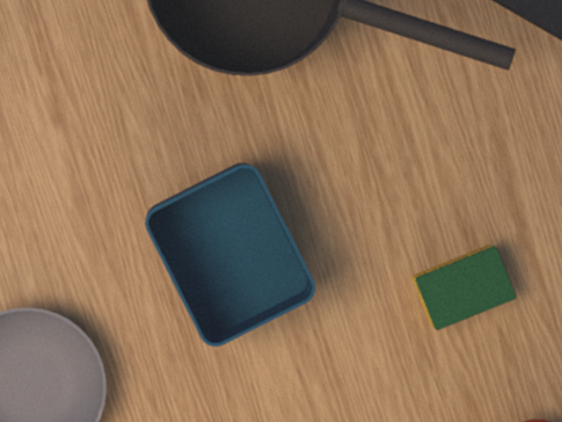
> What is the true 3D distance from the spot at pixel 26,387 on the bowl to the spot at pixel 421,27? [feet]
They're about 1.8 feet apart.
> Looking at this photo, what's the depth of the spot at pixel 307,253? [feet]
The depth is 7.1 feet.
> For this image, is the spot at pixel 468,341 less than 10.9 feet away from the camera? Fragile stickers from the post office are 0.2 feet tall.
yes
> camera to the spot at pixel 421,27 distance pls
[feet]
Roughly 6.7 feet from the viewpoint.
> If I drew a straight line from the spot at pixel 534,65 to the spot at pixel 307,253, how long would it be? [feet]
Close to 1 foot.
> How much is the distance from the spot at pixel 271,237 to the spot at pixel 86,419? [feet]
About 0.9 feet.
